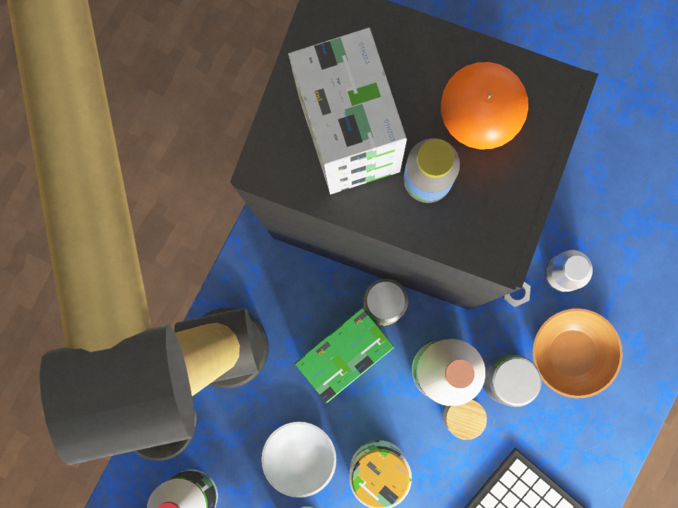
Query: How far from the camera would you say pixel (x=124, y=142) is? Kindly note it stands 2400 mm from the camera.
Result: 2400 mm
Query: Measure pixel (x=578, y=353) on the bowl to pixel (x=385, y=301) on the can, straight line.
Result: 291 mm
